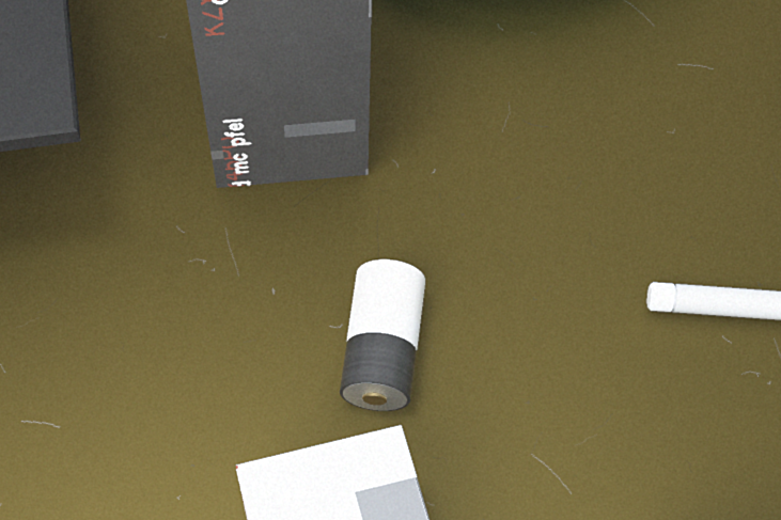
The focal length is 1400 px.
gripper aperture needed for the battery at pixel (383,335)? Approximately 25 millimeters.
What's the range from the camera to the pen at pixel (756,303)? Approximately 524 millimeters.
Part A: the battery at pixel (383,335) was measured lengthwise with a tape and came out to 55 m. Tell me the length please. That 55 m doesn't fit this picture. I'd estimate 55 millimeters.
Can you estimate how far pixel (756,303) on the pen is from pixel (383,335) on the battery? Approximately 143 millimeters.
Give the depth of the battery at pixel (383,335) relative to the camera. Approximately 501 millimeters.
